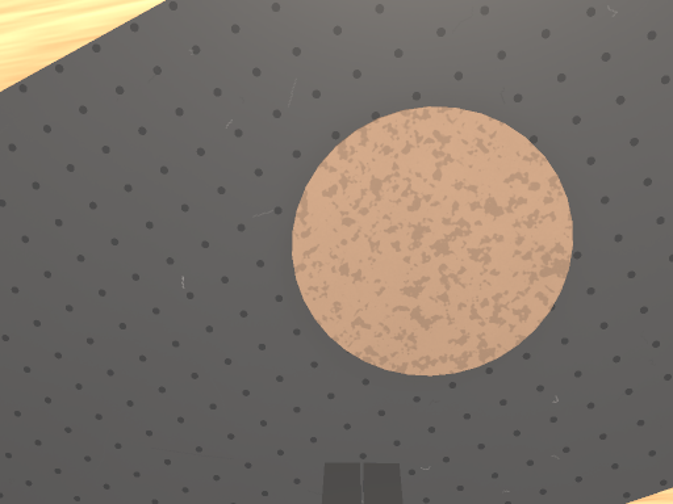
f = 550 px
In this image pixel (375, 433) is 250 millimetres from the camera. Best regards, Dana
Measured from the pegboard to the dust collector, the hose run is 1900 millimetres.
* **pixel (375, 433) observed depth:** 250 millimetres
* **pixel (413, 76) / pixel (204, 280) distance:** 118 millimetres
